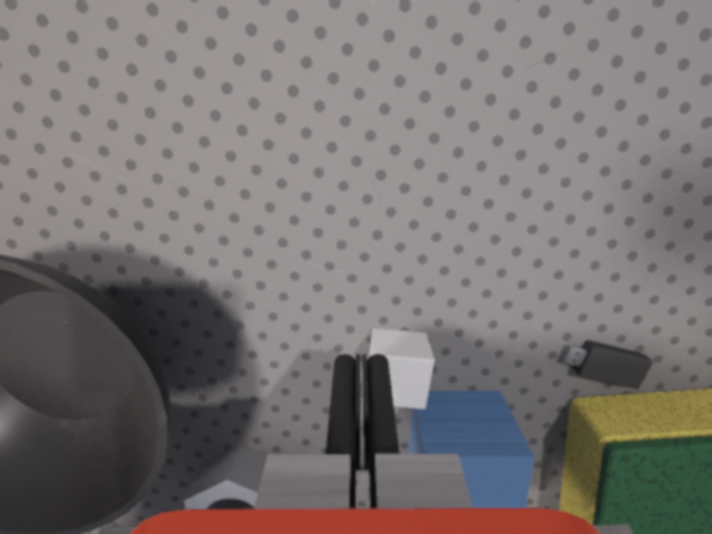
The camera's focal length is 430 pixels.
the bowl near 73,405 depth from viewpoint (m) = 0.186
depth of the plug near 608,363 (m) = 0.176
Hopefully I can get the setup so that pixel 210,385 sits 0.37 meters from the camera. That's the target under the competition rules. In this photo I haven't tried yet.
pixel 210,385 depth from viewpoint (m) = 0.188
